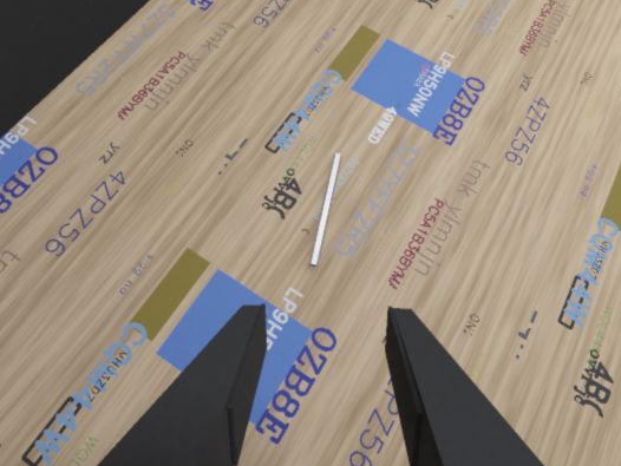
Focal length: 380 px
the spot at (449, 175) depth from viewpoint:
8.5 inches.
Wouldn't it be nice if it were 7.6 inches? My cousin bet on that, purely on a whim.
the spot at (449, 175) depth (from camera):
8.5 inches.
